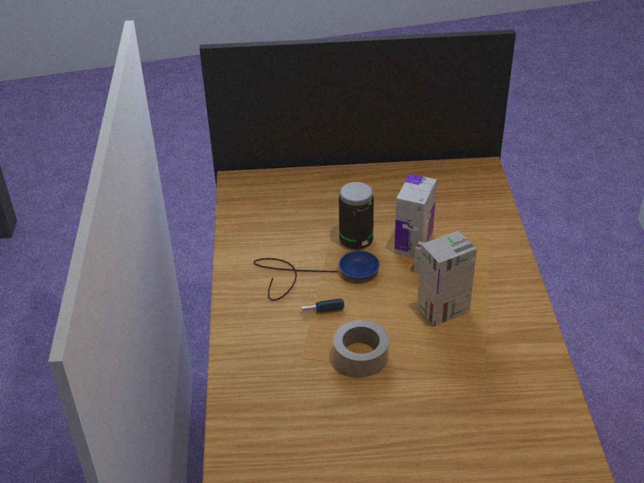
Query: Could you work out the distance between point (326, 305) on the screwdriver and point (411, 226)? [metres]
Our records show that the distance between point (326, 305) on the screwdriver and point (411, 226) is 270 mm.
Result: 0.27
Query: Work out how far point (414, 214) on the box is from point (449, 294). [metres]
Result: 0.22
